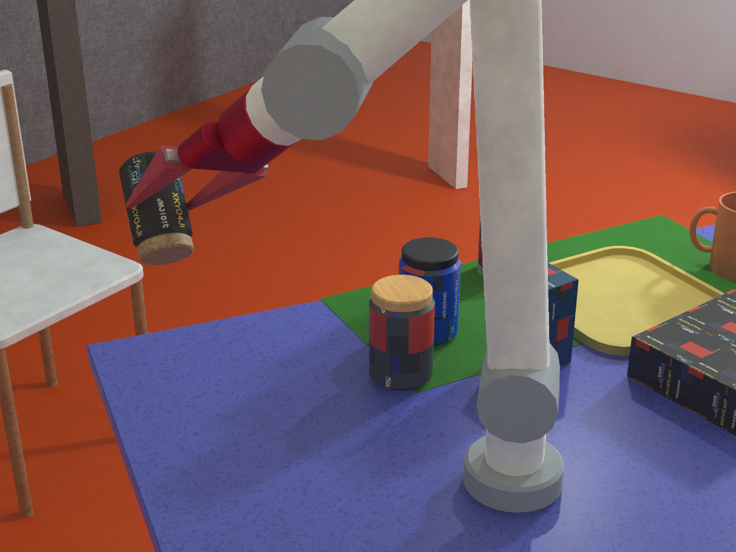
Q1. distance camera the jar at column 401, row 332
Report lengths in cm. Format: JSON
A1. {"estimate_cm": 138.5}

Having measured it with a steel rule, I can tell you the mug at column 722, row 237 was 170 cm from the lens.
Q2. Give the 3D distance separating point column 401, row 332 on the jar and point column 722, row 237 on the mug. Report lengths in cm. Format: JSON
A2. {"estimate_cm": 59.3}

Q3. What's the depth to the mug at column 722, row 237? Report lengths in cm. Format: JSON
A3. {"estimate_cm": 170}

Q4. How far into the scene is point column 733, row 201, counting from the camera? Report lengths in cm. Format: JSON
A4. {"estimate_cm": 173.8}

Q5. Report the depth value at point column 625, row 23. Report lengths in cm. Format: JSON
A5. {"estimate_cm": 525.1}

